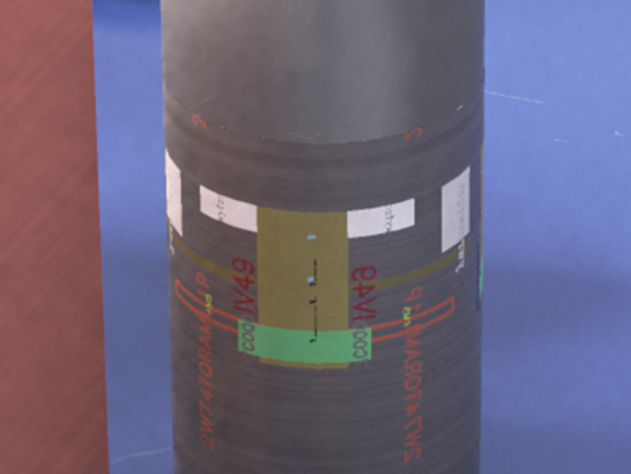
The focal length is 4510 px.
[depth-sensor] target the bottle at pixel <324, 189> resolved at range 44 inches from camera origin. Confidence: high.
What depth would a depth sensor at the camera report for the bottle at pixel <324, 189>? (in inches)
44 inches
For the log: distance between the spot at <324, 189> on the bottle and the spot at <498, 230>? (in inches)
about 8.8 inches
